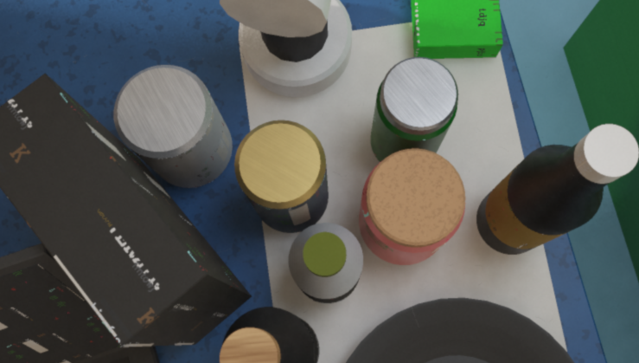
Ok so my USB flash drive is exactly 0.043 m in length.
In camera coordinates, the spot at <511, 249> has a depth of 0.569 m.
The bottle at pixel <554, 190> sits 0.431 m from the camera.
